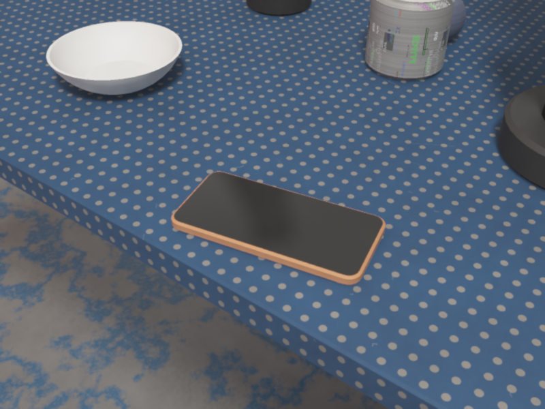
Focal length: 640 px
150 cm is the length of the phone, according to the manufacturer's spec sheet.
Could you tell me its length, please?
Roughly 150 mm. The 150 cm figure must have the wrong number or unit.

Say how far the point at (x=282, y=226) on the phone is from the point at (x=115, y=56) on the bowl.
332 mm

